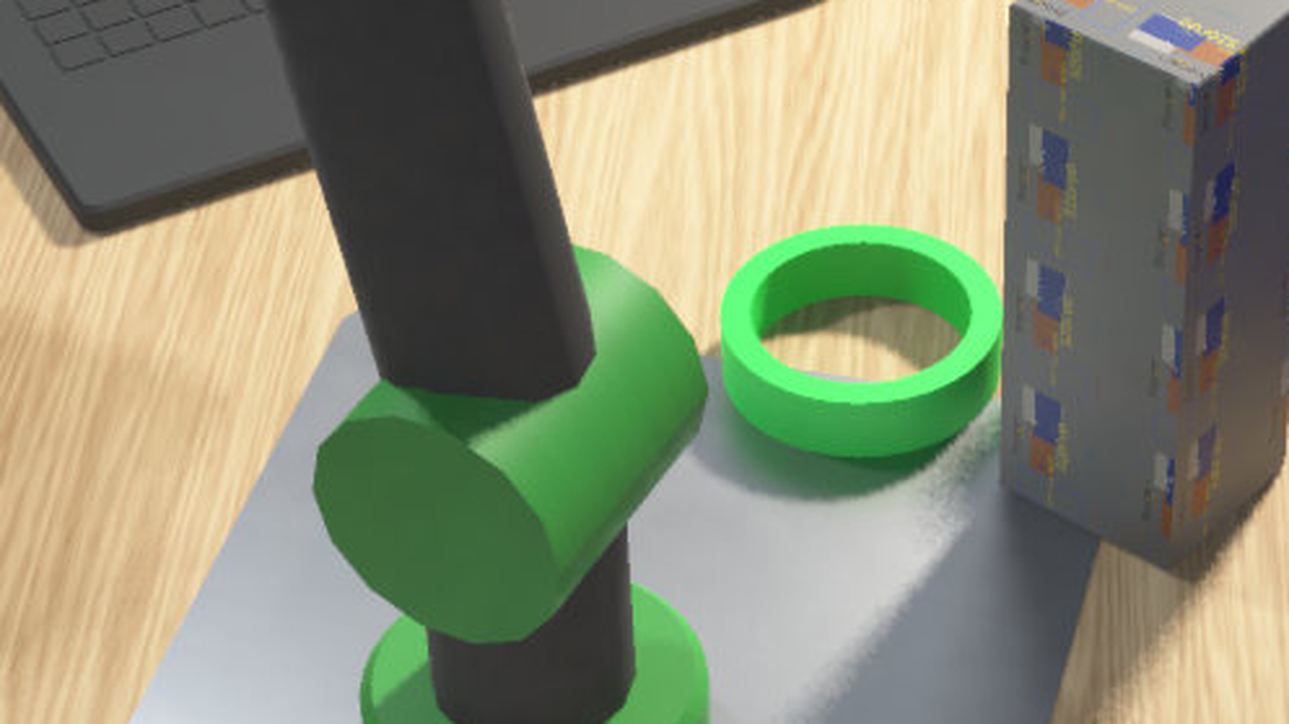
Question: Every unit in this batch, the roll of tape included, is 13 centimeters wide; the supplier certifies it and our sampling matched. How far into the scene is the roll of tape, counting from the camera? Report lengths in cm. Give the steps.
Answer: Physical span: about 13.0 cm (your figure)
Edges: (722, 339), (999, 339)
Apparent span = 999 - 722 = 277 px
Focal length: about 3910 px
Distance = focal length * physical span / apparent span = 3910 * 13.0 / 277 = 183.5 cm
